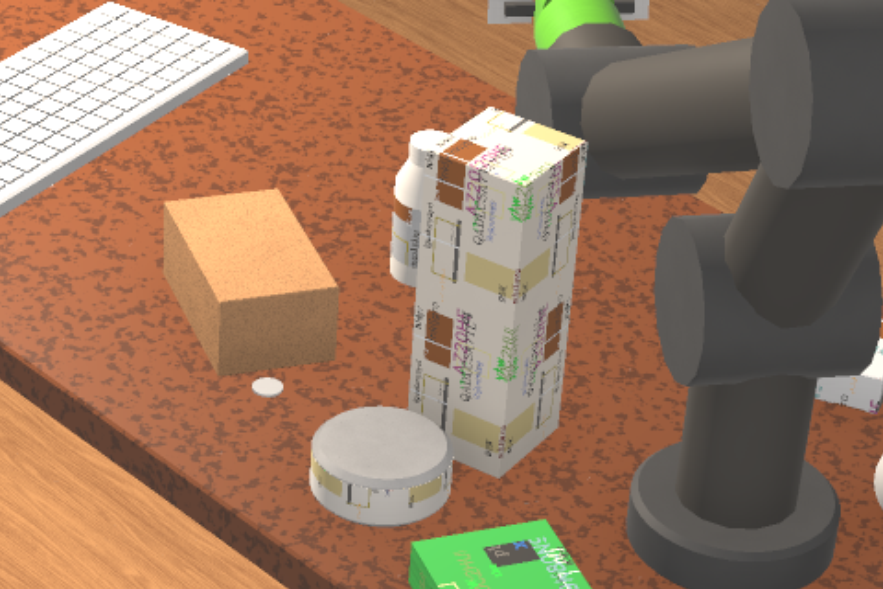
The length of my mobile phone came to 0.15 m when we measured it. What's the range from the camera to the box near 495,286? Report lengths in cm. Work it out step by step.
True size: about 21.7 cm
Edges: (473, 465), (510, 114)
Size in pixels = sqrt((510 - 473)^2 + (465 - 114)^2) = 353 px
Focal length: about 2870 px
Distance from the camera = focal length * true size / size in pixels = 2870 * 21.7 / 353 = 176.4 cm
